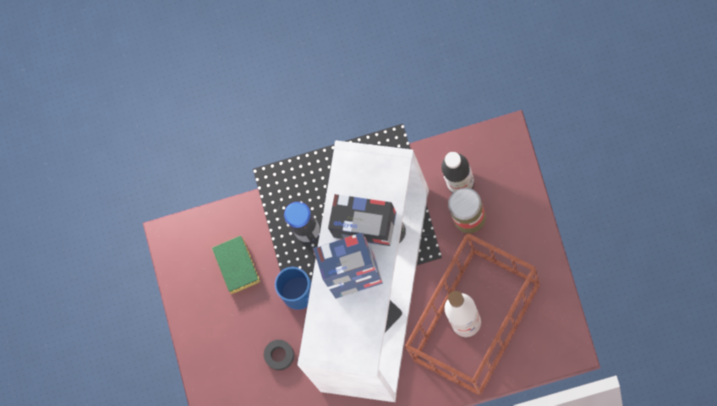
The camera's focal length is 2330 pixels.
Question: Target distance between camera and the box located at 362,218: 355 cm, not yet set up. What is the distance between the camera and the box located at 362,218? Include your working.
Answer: Physical size ~ 12.4 cm
Edges: (329, 215), (394, 224)
Apparent size = sqrt((394 - 329)**2 + (224 - 215)**2) = 66 px
Depth = focal length * physical size / apparent size = 2330 * 12.4 / 66 = 437.8 cm
